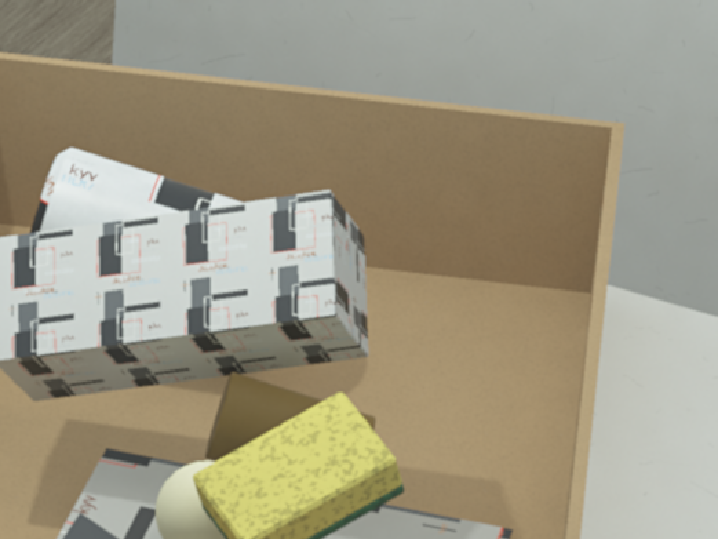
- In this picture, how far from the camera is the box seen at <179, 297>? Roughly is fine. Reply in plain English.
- About 2.6 m from the camera.
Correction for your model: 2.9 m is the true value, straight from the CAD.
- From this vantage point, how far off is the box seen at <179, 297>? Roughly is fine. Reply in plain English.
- 2.9 m from the camera.
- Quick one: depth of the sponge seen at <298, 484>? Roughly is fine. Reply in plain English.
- The depth is 2.8 m.
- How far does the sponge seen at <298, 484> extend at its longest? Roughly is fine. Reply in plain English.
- It's 0.1 m long.
